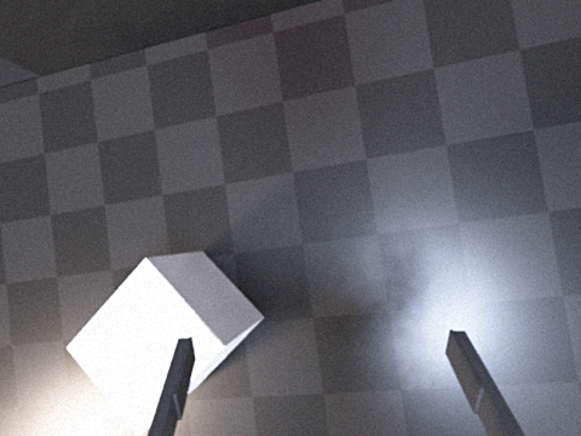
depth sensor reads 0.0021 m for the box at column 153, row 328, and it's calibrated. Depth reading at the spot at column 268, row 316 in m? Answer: Depth: 0.266 m.
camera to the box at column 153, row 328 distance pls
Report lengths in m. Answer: 0.0021 m can't be right. It looks like about 0.206 m.
